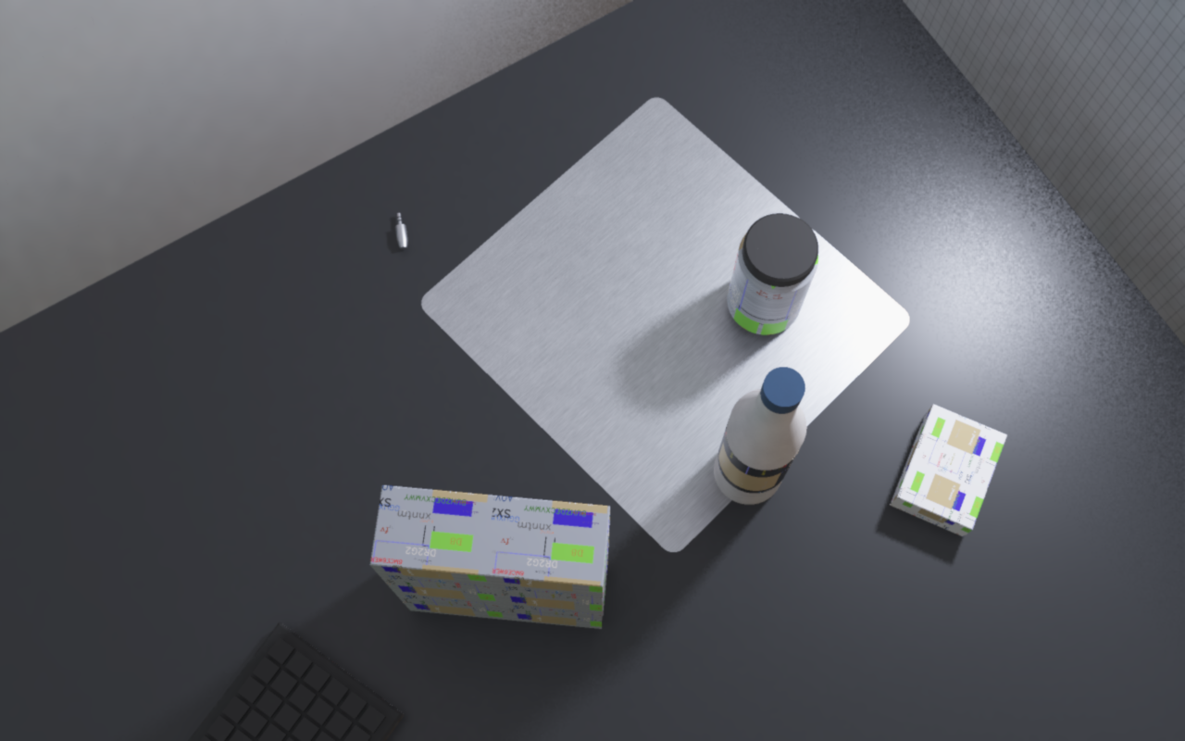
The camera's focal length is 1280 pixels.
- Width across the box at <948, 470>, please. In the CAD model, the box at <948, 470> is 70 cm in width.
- That 70 cm doesn't fit this picture. I'd estimate 70 millimetres.
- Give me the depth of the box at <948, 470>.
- 1093 millimetres
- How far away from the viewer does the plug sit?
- 1189 millimetres
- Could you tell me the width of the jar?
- 64 millimetres
